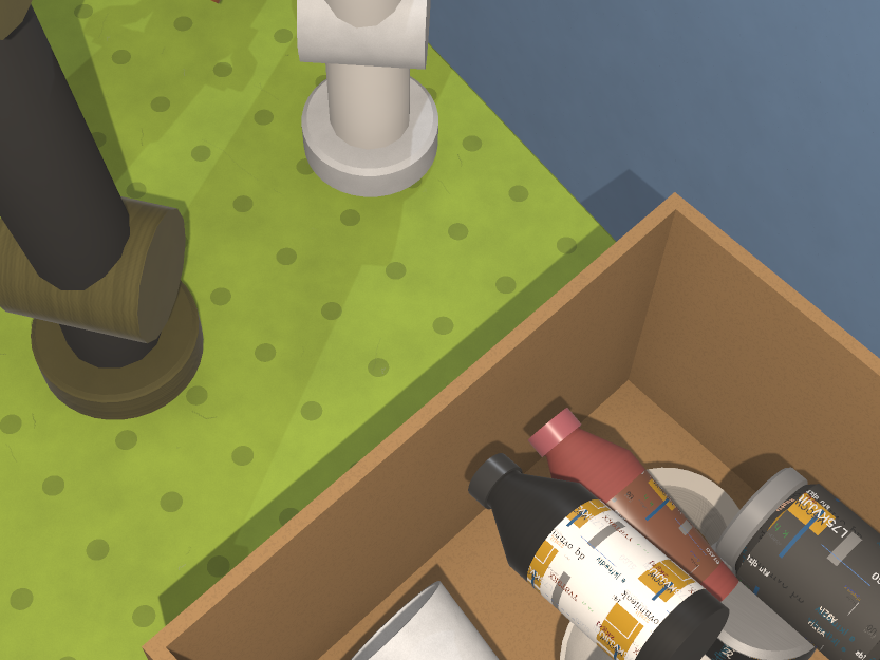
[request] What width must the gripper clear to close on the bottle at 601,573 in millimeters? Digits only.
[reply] 58
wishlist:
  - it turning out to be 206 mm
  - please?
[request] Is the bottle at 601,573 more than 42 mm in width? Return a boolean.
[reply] true
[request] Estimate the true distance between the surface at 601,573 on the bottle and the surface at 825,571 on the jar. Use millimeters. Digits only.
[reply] 137
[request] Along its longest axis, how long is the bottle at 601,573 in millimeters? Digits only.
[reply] 157
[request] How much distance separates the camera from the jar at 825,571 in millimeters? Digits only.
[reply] 834
